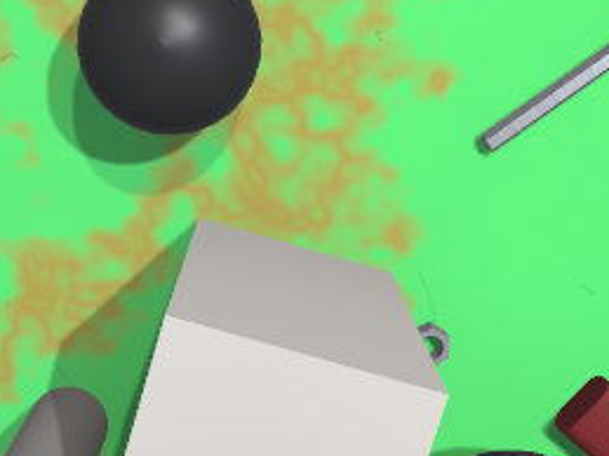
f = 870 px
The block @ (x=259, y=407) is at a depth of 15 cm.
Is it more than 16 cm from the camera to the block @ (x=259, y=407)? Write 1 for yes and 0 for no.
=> 0
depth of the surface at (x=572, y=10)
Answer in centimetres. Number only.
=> 20
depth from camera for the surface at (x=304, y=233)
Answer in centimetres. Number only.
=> 21
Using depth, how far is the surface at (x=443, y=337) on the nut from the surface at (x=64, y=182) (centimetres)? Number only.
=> 10
